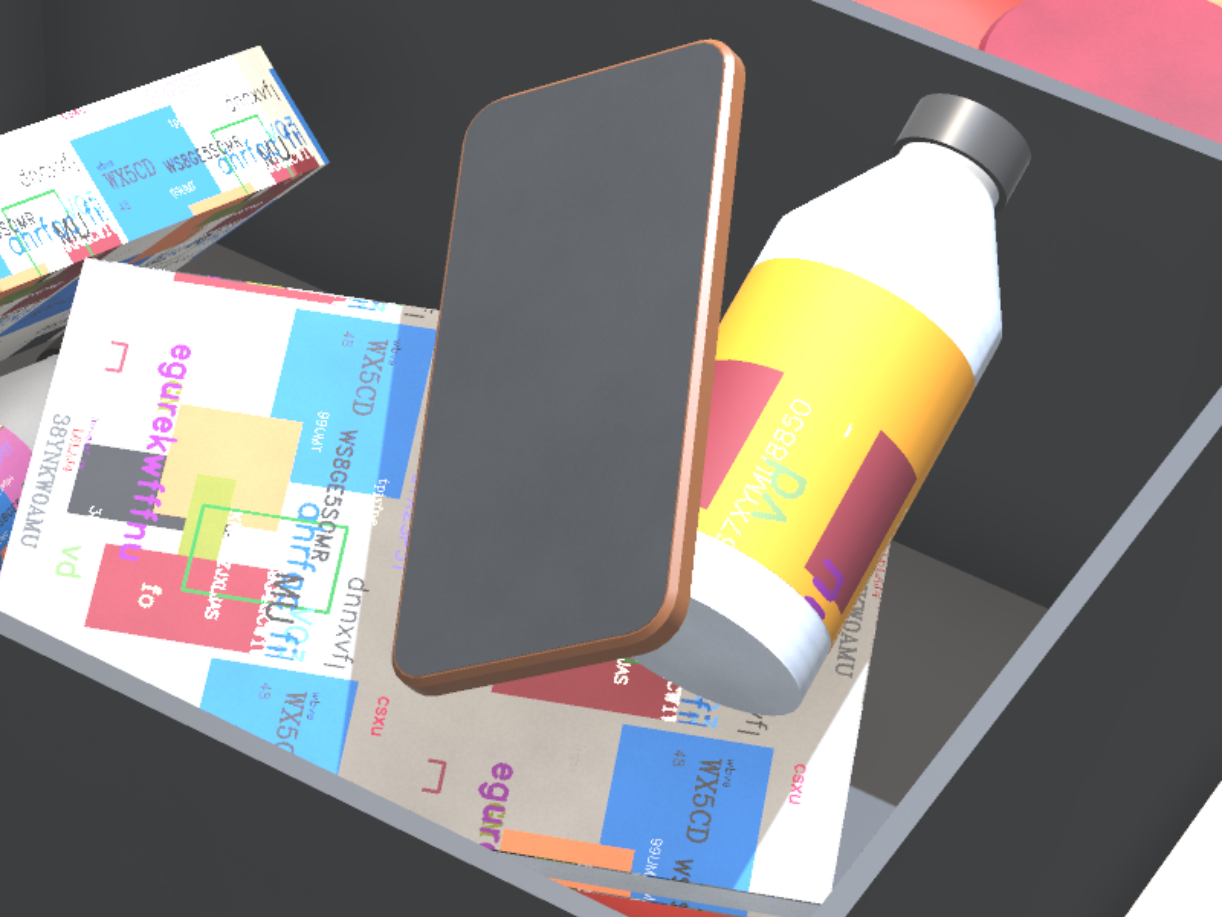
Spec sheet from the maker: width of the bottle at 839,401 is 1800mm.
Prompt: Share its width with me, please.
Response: I think there's been a mix-up: it looks like 58mm, not 1800mm.

